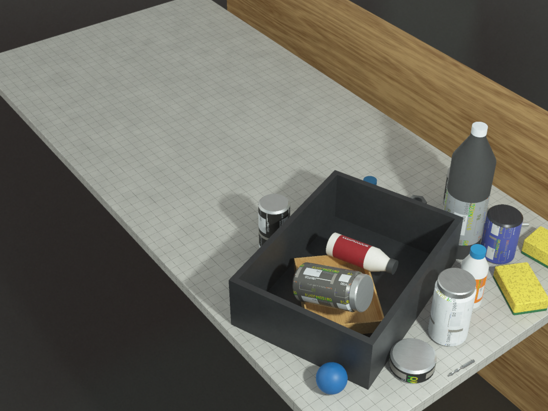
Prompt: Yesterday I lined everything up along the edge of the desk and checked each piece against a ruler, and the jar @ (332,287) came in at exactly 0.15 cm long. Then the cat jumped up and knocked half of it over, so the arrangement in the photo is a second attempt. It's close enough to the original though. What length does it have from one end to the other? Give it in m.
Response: It looks closer to 0.15 metres, so I'd double-check that 0.15 cm.

